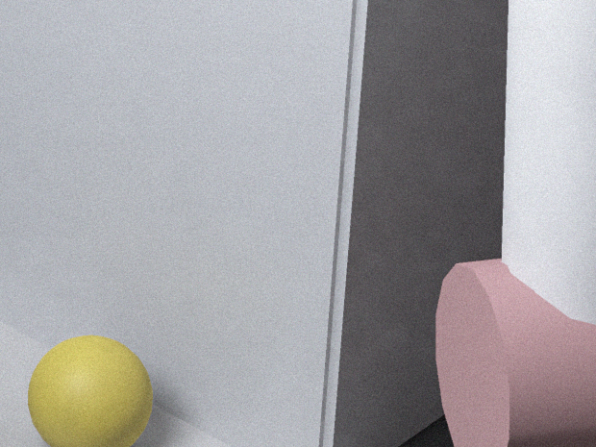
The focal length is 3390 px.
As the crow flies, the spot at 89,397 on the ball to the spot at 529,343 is 0.32 m.
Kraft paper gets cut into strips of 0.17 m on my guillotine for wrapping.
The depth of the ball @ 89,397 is 1.77 m.
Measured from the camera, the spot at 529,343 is 1.54 m away.
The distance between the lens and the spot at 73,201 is 1.83 m.
